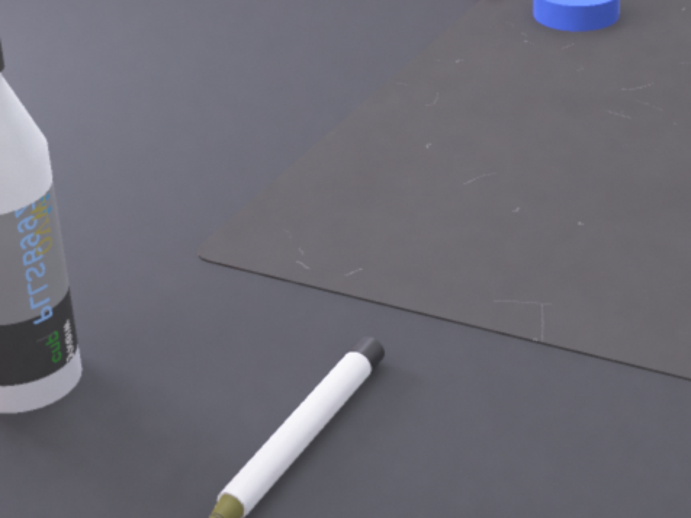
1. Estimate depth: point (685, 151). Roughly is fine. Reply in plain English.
Seen from the camera, point (685, 151) lies at a depth of 90 centimeters.
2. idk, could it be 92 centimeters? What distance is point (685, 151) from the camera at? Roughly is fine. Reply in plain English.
Measured from the camera, point (685, 151) is 90 centimeters away.
